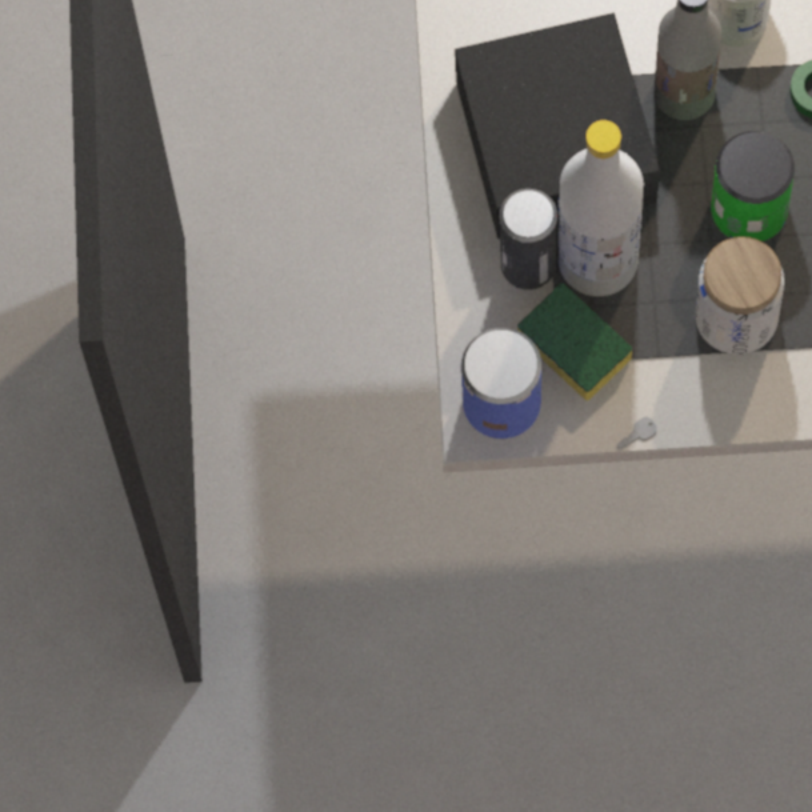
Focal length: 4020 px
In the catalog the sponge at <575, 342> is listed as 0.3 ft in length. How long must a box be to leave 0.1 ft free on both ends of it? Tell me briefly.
That comes to 0.5 ft.
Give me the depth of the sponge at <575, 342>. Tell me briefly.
It's 11.5 ft away.
